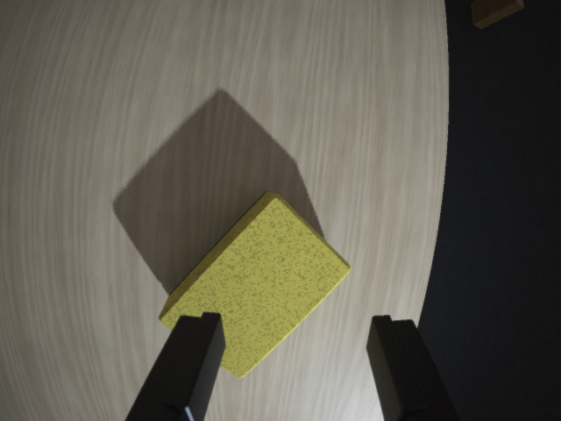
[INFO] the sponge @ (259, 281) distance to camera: 5.8 in.
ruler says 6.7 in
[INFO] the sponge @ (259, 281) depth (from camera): 6.7 in.
